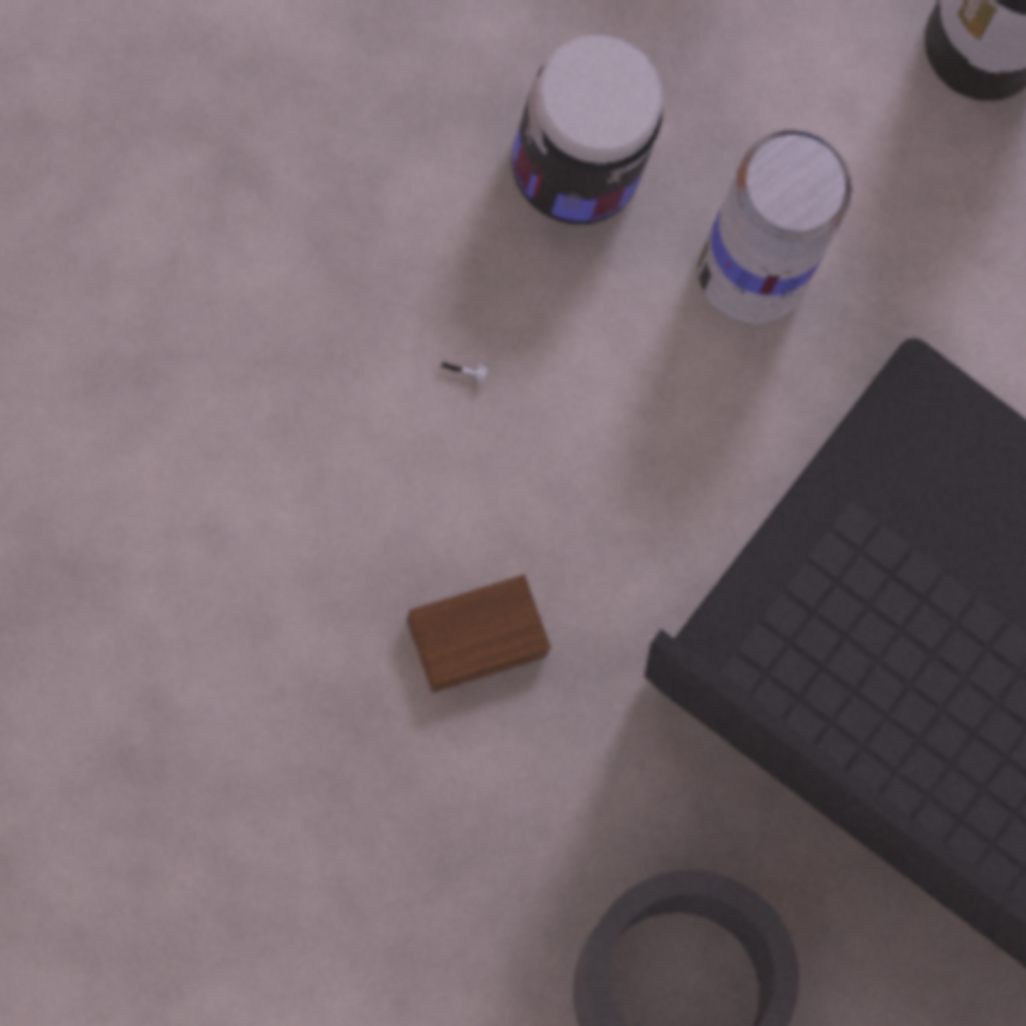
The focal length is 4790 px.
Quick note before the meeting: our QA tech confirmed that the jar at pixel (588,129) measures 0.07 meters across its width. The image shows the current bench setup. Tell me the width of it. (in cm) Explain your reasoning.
Actual size = 7.0 cm (as stated)
There's nothing to calculate: the width is 7.0 cm.
